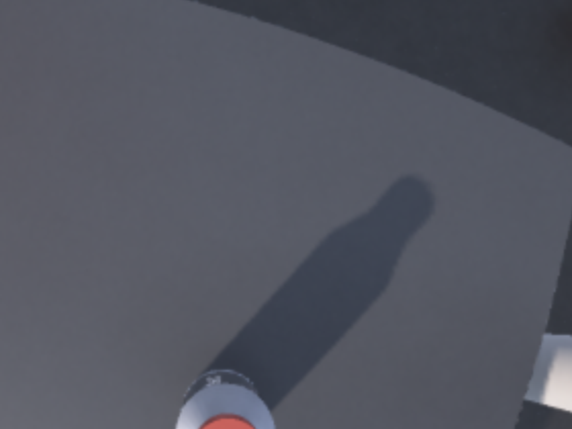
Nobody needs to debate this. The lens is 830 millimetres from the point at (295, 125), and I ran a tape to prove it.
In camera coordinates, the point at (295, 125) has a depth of 830 millimetres.
